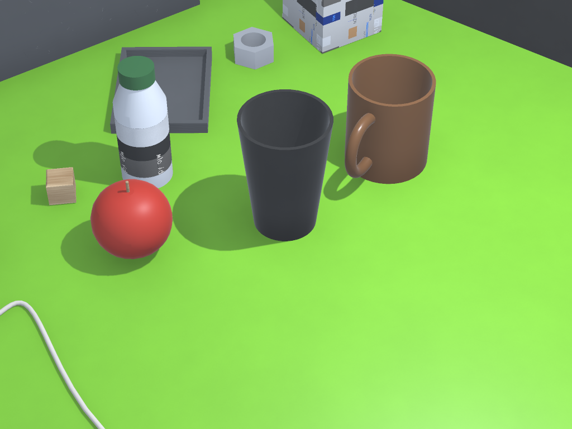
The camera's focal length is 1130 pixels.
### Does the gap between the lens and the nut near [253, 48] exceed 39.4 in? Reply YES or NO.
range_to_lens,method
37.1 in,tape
NO

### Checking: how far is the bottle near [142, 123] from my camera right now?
31.4 in

